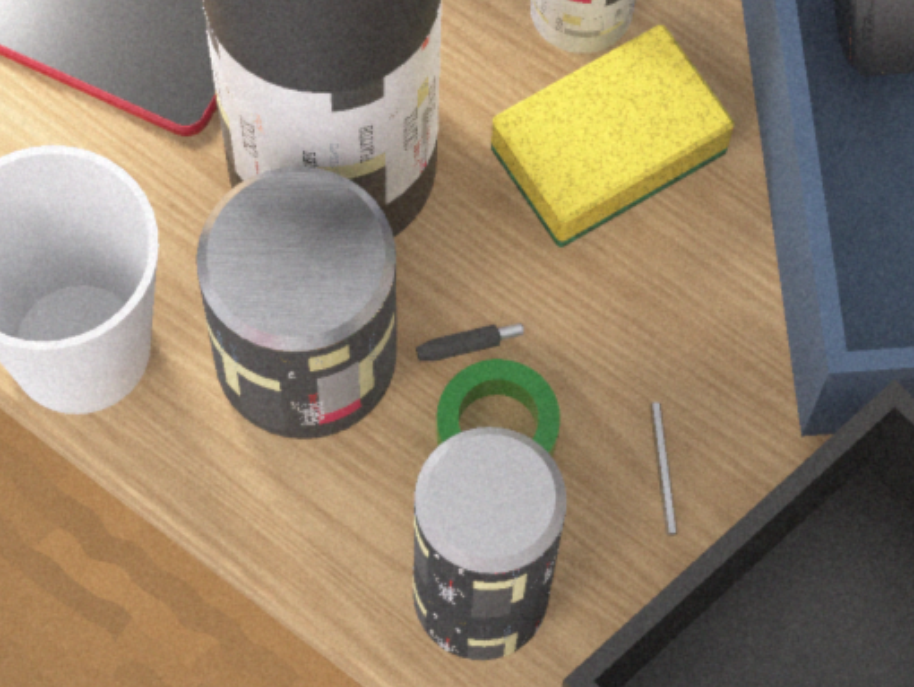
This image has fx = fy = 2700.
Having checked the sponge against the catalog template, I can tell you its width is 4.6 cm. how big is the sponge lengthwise It's 6.8 cm long.
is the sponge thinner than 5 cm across Yep.
